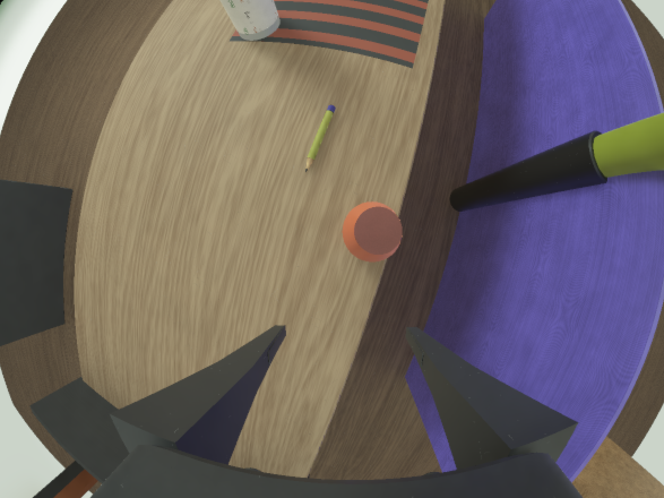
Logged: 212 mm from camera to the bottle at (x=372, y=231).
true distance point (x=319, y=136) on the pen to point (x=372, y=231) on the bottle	216 mm.
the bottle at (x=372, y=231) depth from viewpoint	212 mm.
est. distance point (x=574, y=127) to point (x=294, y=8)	723 mm.
